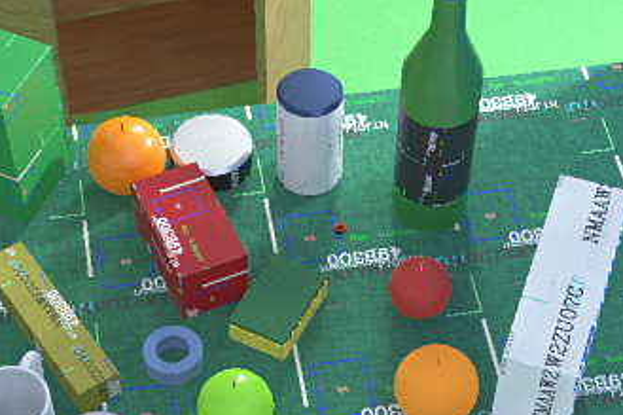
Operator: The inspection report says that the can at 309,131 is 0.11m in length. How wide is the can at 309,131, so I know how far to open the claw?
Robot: 0.05m
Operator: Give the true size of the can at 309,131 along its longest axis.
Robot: 0.11m
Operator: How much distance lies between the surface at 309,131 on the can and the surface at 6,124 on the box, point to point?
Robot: 0.25m
